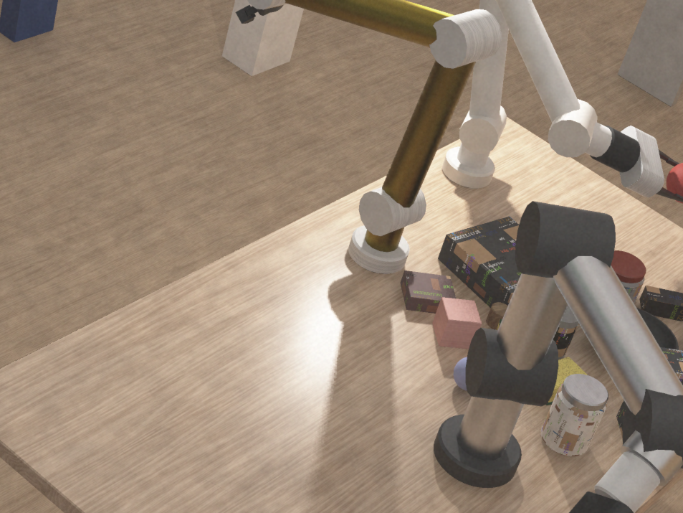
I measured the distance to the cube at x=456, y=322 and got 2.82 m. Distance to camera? 2.82 m
